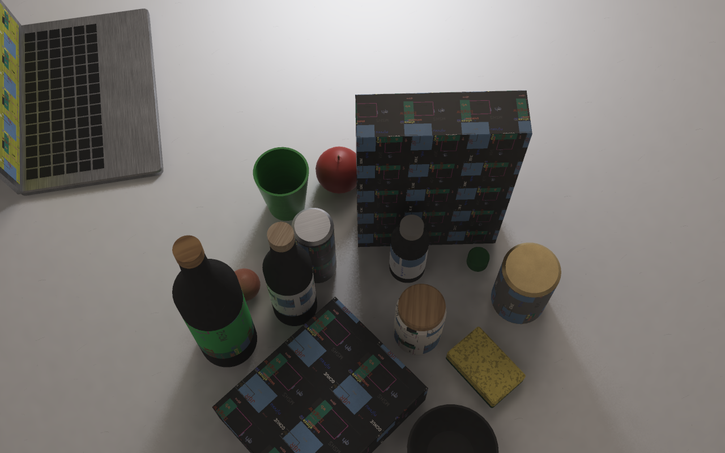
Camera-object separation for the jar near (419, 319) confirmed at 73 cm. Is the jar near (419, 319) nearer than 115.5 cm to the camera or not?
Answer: Yep.
